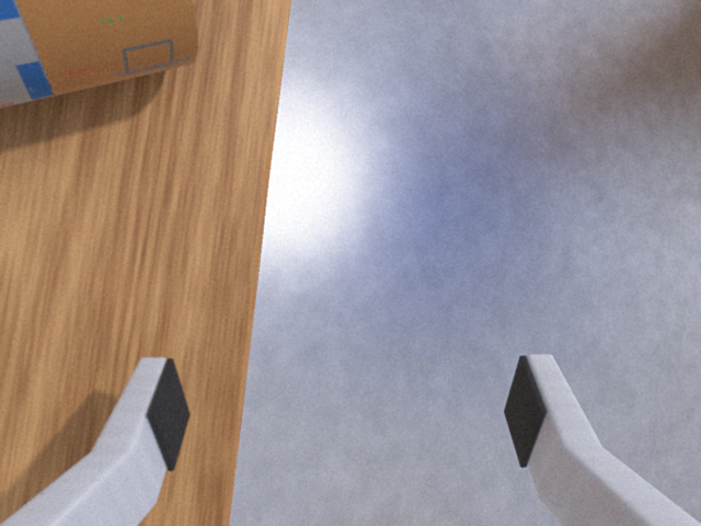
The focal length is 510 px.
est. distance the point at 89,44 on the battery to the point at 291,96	960 mm.
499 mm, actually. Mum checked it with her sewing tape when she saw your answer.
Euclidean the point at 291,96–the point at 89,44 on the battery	499 mm.
